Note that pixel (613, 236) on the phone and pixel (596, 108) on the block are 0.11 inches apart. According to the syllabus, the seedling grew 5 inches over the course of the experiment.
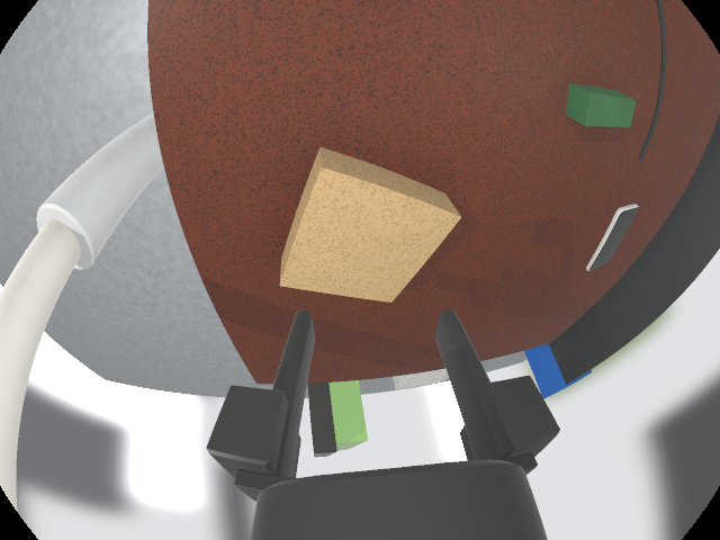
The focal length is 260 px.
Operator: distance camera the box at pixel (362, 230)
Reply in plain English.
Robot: About 7 inches.
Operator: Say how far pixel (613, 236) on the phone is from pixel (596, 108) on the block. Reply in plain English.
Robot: That 0.11 inches doesn't fit this picture. I'd estimate 12 inches.
